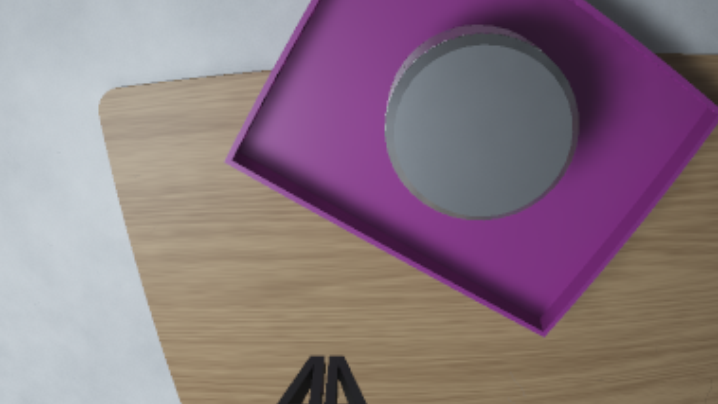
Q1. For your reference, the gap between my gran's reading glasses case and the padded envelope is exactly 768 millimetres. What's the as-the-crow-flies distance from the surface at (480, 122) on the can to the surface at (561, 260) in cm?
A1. 10.8 cm.

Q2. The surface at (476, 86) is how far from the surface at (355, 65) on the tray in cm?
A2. 6.4 cm.

